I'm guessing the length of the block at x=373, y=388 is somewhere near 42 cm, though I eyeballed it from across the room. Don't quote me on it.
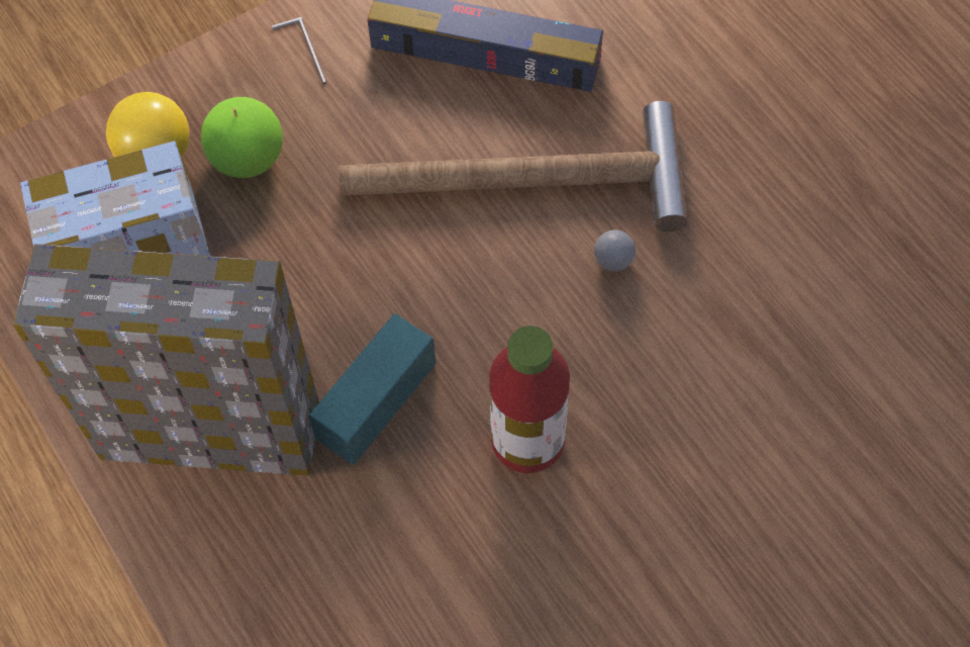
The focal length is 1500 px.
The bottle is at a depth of 102.2 cm.
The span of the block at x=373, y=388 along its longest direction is 11.1 cm.
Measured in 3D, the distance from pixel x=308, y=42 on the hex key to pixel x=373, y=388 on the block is 36.1 cm.
